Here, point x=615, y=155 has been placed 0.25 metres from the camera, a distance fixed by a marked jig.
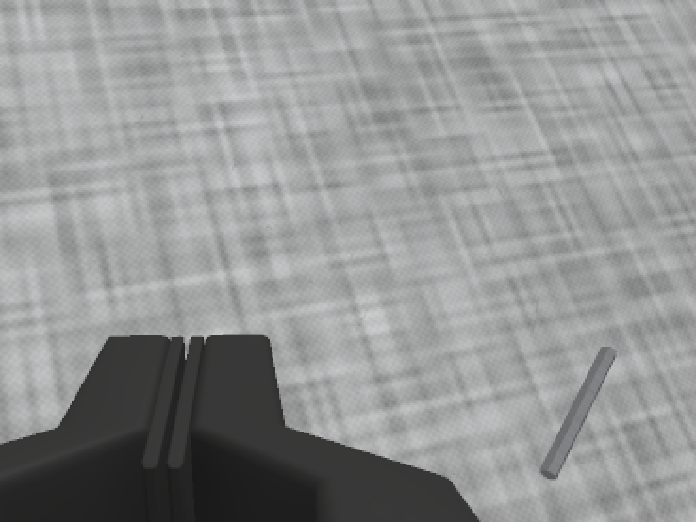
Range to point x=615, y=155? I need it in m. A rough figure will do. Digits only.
0.25
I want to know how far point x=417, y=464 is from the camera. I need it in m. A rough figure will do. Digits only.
0.19
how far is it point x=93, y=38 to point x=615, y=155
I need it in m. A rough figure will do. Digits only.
0.15
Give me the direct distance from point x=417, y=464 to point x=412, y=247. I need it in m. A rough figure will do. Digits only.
0.05
